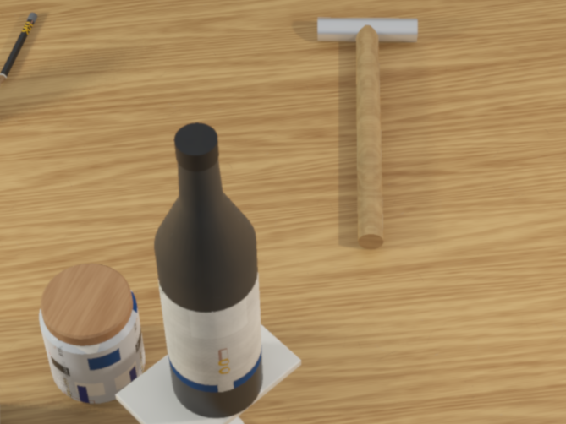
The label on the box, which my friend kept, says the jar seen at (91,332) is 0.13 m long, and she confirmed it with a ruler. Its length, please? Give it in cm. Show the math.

True span = 13.0 cm (given)
So the length is 13.0 cm.
